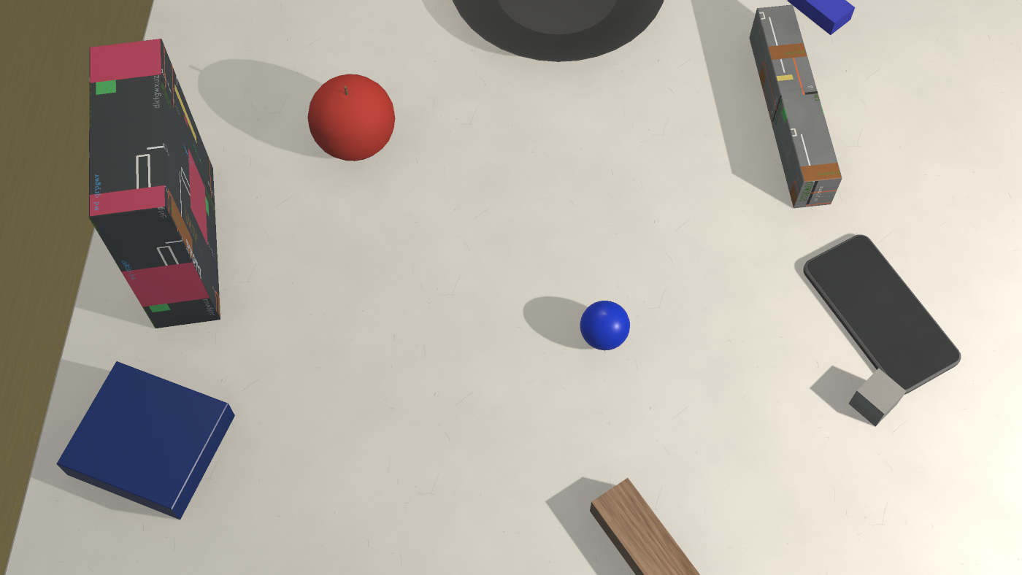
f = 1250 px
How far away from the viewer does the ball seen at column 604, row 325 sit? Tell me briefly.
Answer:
Roughly 1.047 meters.
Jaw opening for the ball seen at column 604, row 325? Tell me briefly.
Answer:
Roughly 0.042 meters.
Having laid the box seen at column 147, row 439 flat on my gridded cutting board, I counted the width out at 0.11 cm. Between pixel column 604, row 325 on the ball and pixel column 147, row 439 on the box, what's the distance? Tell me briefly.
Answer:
It comes to 0.387 meters.
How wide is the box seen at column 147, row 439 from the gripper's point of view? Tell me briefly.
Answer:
Roughly 0.11 meters. The 0.11 cm figure must have the wrong number or unit.
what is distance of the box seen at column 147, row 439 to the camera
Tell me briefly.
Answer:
The camera is 1.015 meters from the box seen at column 147, row 439.
